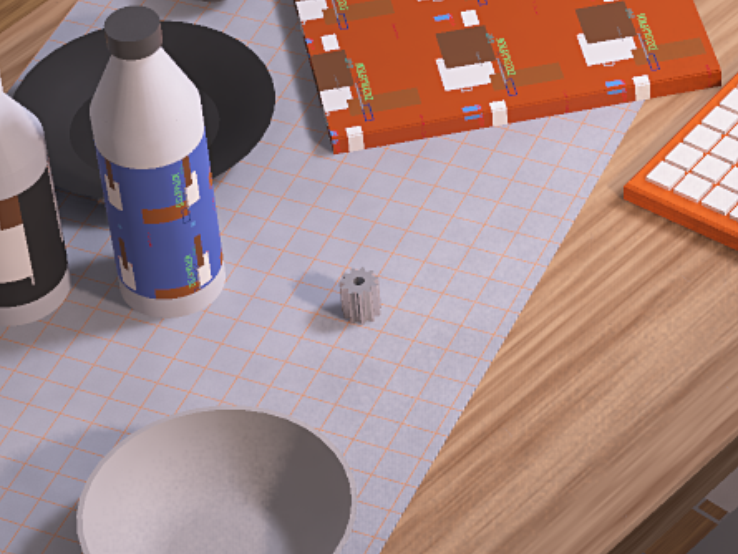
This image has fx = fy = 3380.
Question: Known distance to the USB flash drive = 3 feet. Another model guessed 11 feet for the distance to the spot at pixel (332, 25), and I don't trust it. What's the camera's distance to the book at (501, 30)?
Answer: Around 7 feet

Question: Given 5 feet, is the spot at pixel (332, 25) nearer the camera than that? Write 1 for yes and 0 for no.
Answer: 0

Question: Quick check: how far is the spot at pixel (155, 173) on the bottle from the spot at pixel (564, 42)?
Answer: Around 1 foot

